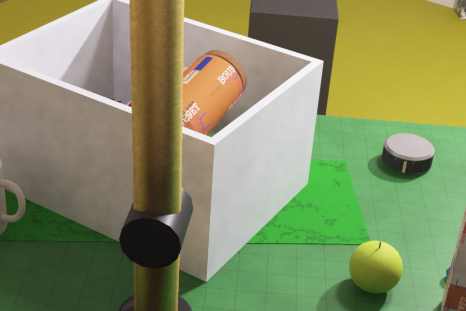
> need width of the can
roughly 0.3 ft
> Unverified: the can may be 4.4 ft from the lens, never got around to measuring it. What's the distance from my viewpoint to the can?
roughly 4.8 ft
